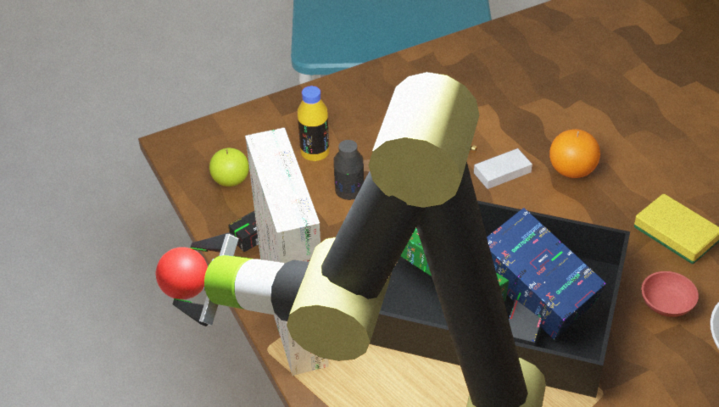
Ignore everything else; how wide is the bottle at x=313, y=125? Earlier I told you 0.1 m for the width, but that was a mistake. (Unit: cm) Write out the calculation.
Distance from the camera ~ 190.6 cm
Edges: (299, 124), (327, 122)
Span in pixels = sqrt((327 - 299)**2 + (124 - 122)**2) = 28 px
Focal length ~ 1150 px
Real span = distance from the camera * span in pixels / focal length = 190.6 * 28 / 1150 = 4.6 cm
